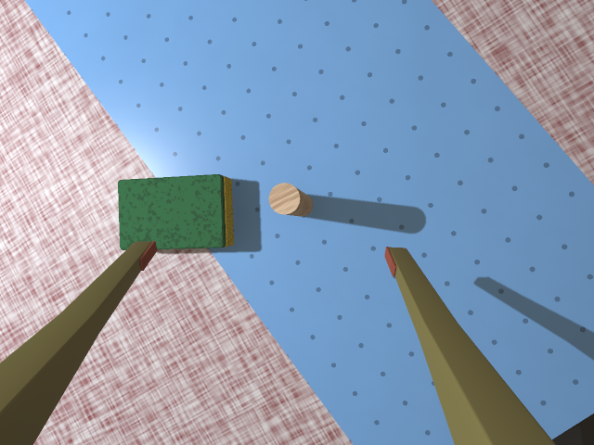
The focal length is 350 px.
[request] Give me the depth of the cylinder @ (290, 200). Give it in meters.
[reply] 0.207 meters.
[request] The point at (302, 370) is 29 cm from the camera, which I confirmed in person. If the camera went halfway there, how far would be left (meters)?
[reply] 0.145 meters.
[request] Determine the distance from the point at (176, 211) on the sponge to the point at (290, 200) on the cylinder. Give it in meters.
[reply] 0.112 meters.
